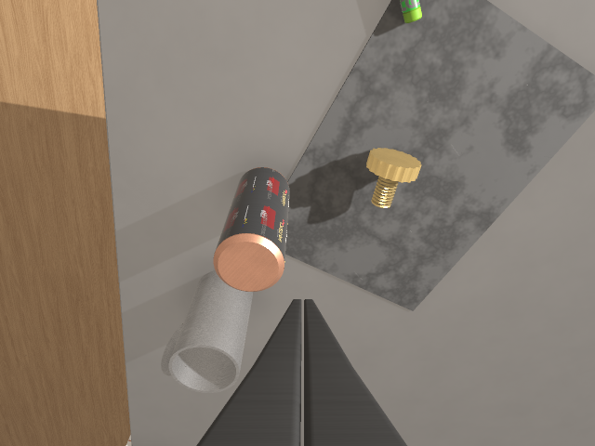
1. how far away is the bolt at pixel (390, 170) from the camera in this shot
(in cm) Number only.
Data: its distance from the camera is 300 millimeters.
30
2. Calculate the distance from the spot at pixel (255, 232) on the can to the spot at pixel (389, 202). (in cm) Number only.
13.2
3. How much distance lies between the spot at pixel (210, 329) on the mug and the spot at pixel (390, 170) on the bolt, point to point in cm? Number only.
19.2
